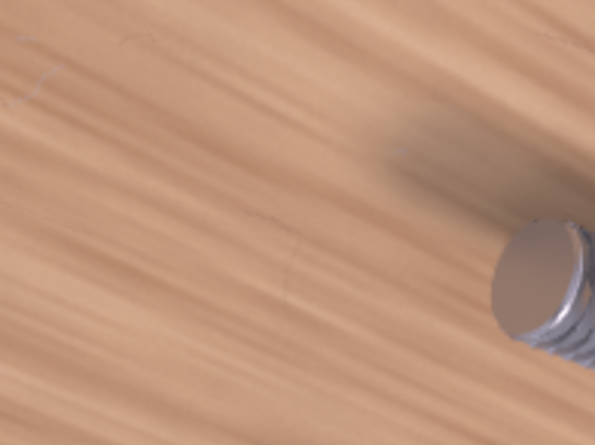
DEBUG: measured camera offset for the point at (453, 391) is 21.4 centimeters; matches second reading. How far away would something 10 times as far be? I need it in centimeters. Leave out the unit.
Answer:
214
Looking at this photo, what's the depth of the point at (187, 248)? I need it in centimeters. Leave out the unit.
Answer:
18.8
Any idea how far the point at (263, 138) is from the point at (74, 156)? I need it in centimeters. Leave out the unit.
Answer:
2.3
